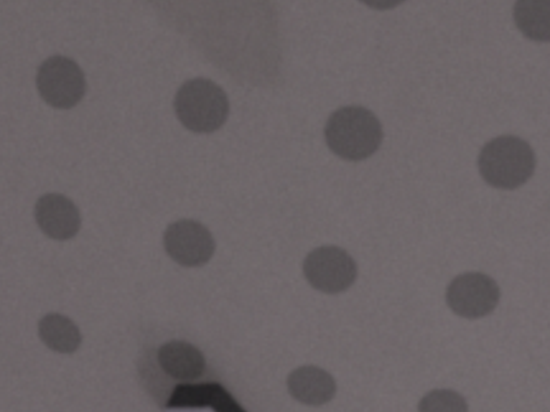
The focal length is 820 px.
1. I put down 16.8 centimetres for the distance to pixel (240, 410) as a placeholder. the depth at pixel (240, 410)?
19.8 centimetres
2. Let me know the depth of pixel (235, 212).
17.8 centimetres
